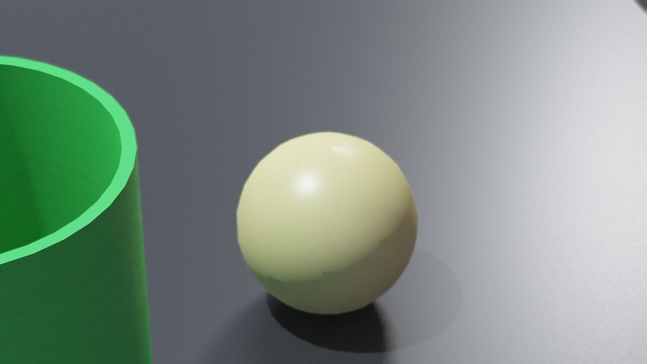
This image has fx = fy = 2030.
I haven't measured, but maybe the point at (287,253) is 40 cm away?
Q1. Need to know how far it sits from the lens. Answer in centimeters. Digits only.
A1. 50

